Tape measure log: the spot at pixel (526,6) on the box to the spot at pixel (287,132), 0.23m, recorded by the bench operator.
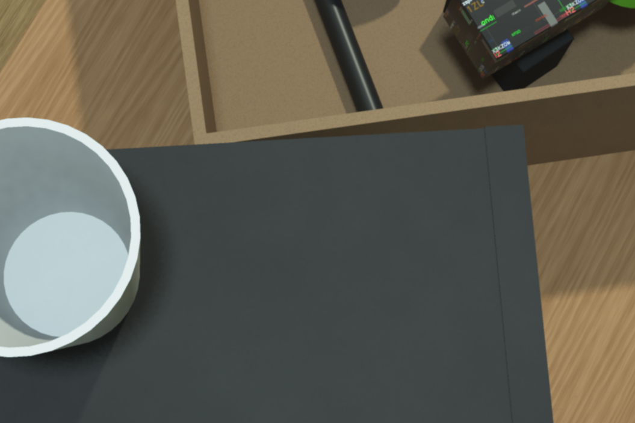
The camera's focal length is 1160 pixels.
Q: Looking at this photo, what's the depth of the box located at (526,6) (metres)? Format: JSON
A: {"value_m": 0.95}
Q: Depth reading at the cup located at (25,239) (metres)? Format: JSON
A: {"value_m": 0.47}
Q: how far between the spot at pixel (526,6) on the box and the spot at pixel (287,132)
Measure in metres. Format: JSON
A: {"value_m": 0.23}
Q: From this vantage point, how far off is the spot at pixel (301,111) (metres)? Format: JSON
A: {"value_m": 1.12}
